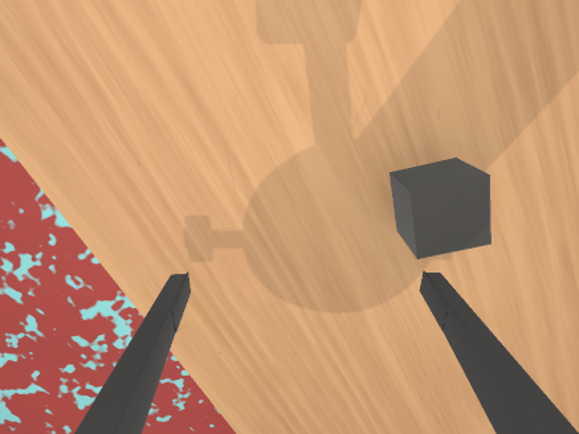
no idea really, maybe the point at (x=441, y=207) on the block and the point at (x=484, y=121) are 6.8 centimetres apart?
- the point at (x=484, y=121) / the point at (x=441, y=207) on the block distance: 4.9 centimetres
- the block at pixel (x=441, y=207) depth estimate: 13.9 centimetres
